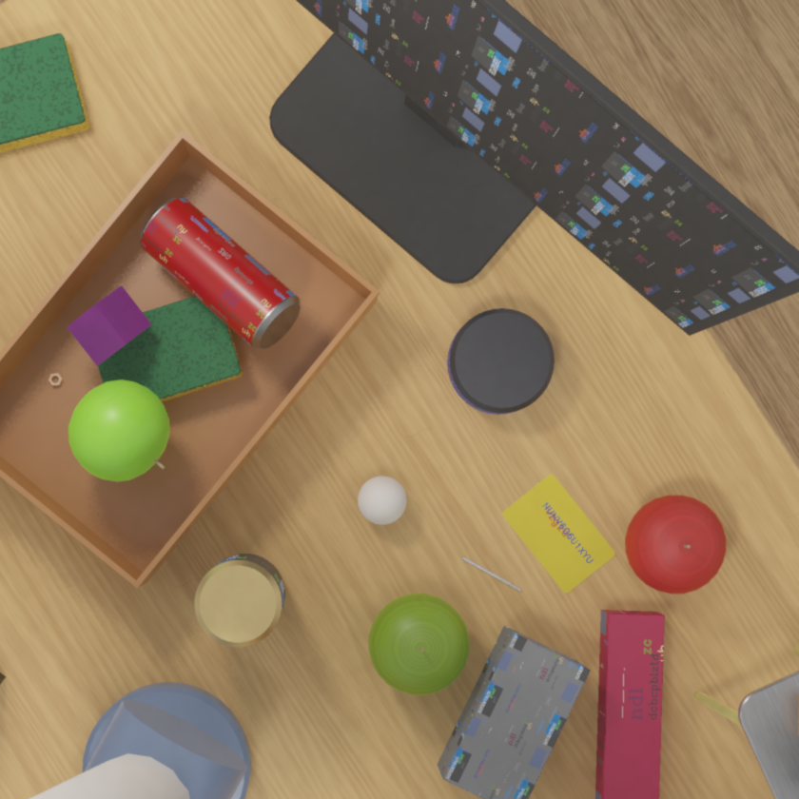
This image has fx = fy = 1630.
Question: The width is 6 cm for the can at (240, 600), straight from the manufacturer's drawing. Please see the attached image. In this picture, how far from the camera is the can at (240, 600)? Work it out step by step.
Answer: Actual size = 6.0 cm (as stated)
Edge pixels: (195, 600), (283, 600)
Size in pixels = 283 − 195 = 88 px
Depth = focal length × actual size / size in pixels = 1630 × 6.0 / 88 = 111.1 cm
